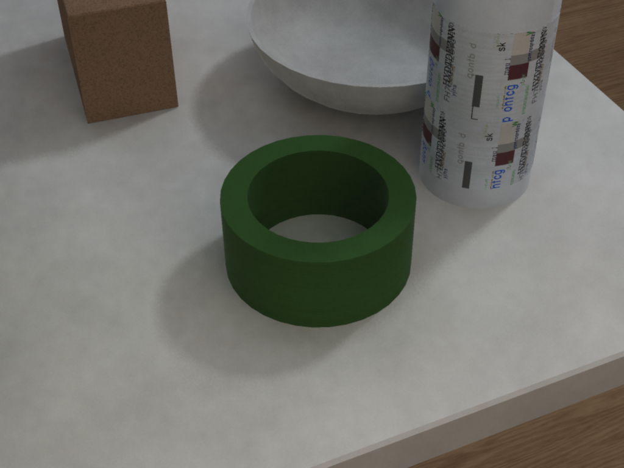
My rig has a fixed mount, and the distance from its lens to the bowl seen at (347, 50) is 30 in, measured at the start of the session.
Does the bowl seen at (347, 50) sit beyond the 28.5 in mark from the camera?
Yes

